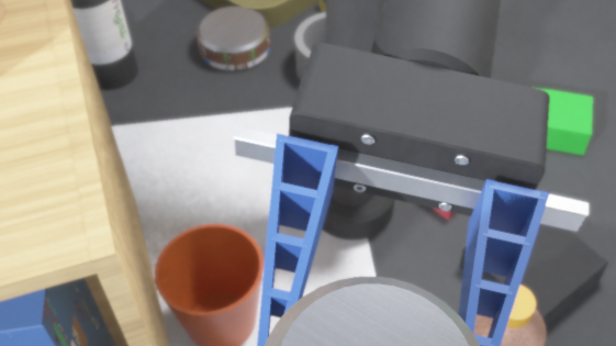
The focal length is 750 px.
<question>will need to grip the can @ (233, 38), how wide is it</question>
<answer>Approximately 8.4 centimetres.</answer>
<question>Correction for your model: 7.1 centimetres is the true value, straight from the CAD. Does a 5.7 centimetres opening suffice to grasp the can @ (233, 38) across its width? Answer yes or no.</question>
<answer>No.</answer>
